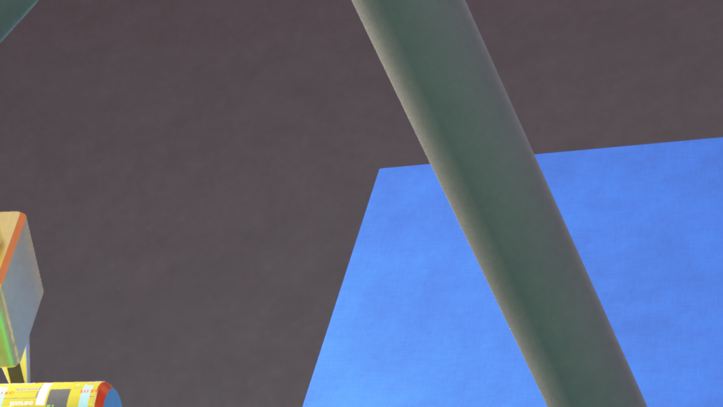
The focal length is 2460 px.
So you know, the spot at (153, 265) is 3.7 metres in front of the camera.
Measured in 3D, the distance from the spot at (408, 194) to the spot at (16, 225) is 0.75 metres.
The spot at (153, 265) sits 3.7 metres from the camera.
